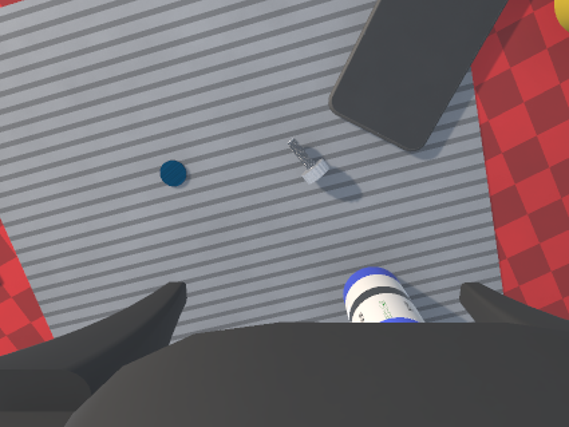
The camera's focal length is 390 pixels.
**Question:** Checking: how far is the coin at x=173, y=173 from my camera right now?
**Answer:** 28.9 centimetres

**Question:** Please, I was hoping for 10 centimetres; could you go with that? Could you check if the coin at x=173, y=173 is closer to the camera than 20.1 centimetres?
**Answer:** Nope

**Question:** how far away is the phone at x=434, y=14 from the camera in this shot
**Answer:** 25.2 centimetres

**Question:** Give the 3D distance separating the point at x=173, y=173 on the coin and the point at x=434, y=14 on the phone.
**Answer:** 21 centimetres

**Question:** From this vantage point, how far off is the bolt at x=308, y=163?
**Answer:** 27.4 centimetres

